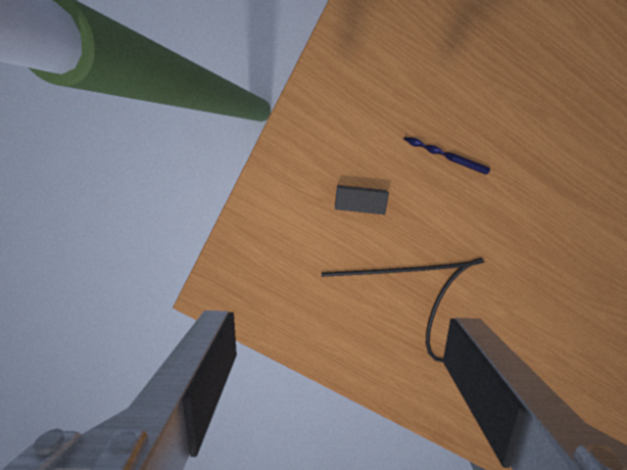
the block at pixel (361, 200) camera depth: 339 millimetres
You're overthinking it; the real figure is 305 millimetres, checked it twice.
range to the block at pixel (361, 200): 305 millimetres
